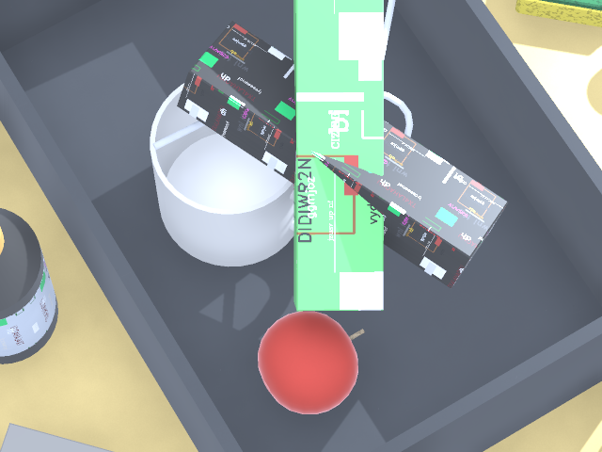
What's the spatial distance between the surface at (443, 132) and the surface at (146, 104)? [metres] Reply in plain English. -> That's roughly 0.185 m.
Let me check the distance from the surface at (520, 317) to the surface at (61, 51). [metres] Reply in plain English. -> About 0.332 m, straight-line.
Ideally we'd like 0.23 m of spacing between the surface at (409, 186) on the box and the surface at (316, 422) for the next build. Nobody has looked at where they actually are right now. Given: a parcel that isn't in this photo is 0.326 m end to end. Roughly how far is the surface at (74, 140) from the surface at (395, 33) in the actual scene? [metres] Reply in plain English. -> 0.213 m
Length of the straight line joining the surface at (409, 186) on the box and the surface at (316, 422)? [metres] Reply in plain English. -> Estimated: 0.164 m.
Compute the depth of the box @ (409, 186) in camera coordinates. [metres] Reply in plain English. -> I'd say 1.147 m.
